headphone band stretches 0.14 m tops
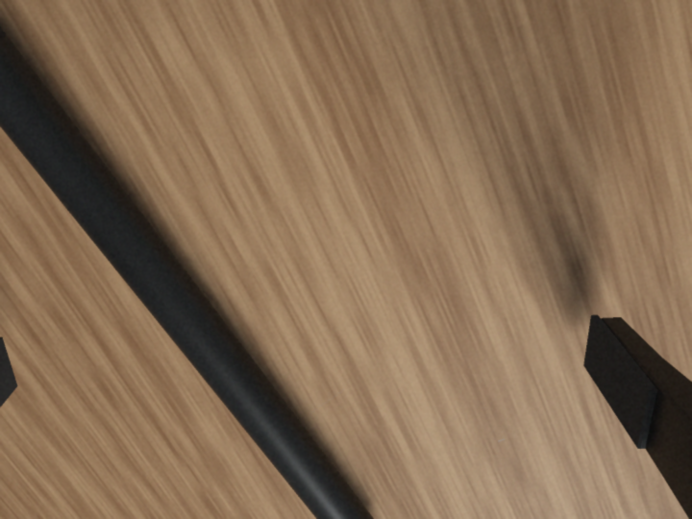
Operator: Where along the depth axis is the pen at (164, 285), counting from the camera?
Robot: Roughly 0.102 m
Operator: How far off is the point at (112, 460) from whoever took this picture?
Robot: Roughly 0.128 m
